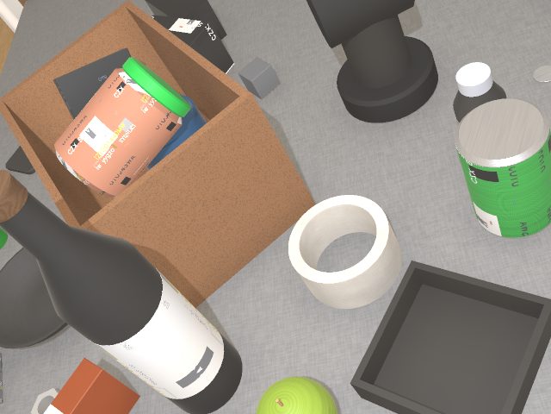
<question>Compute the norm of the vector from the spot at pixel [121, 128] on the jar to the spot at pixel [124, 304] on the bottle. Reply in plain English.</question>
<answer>From the spot at pixel [121, 128] on the jar to the spot at pixel [124, 304] on the bottle it is 8.7 in.</answer>
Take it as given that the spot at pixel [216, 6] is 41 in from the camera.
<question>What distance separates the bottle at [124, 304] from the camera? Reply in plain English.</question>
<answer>The bottle at [124, 304] has a depth from the camera of 18.9 in.</answer>
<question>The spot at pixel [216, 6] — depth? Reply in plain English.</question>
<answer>The depth of the spot at pixel [216, 6] is 41 in.</answer>
